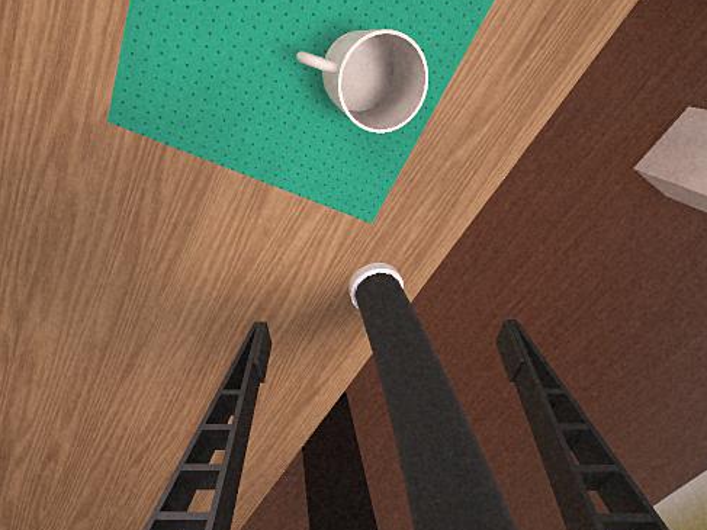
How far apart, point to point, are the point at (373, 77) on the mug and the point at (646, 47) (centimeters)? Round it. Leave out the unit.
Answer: 129
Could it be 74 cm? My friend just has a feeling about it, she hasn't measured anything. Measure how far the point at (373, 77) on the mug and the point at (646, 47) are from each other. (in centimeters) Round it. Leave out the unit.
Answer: 129
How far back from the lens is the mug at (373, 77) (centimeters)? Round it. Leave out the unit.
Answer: 45
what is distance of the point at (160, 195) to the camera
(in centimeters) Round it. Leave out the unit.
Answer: 48
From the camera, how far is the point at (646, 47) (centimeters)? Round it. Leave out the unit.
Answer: 121
